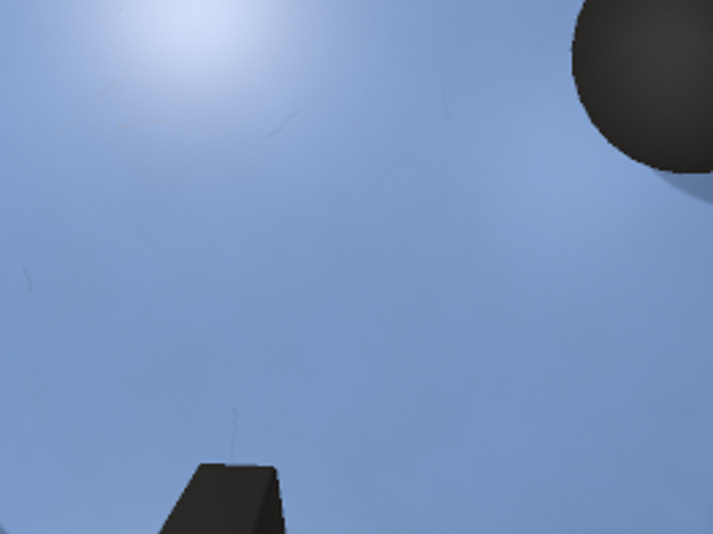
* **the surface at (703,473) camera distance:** 0.258 metres
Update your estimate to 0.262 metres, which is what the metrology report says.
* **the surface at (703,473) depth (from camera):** 0.262 metres
